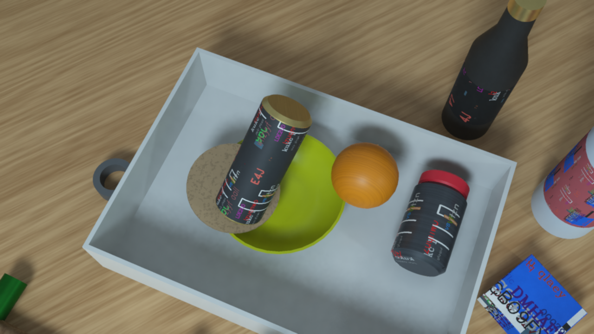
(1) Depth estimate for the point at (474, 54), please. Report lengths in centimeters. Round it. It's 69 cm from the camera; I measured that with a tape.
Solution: 69 cm
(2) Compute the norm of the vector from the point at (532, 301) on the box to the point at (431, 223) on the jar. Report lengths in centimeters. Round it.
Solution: approximately 14 cm
